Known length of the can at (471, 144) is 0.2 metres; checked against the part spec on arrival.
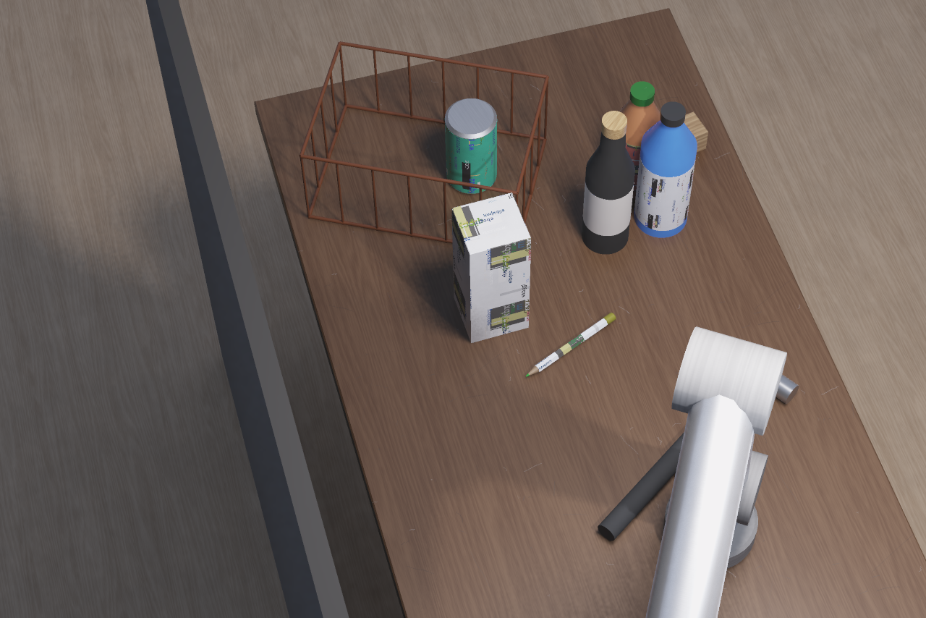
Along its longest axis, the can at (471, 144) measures 0.2 metres.
